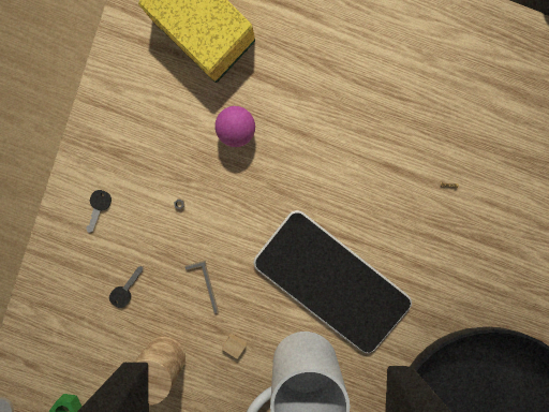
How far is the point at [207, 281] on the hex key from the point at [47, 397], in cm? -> 22.6
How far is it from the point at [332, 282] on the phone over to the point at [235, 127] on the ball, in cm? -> 18.7
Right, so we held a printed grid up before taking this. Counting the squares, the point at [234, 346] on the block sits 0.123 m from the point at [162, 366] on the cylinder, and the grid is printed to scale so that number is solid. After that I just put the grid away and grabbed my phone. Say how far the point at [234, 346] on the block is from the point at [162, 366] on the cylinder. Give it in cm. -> 12.3
